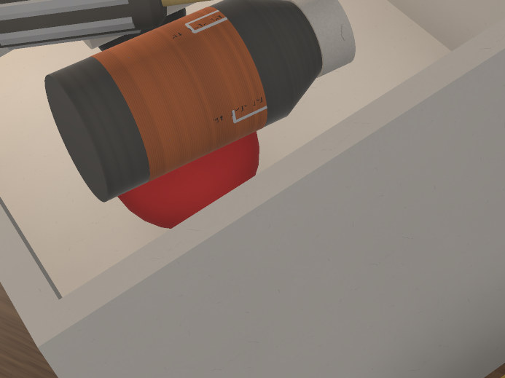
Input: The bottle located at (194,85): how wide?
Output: approx. 4.4 cm
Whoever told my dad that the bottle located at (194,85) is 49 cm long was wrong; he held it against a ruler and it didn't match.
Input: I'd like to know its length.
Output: approx. 10.4 cm
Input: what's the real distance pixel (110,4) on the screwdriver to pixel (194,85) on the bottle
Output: approx. 5.3 cm
